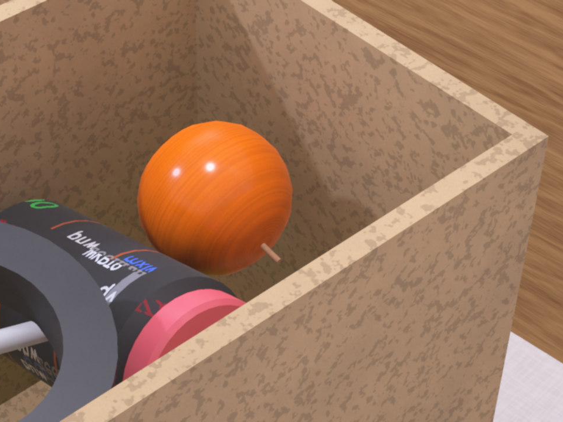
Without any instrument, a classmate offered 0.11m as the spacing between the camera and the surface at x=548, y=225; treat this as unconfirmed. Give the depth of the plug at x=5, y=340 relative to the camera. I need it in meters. 0.532m
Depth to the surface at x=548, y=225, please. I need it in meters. 1.137m
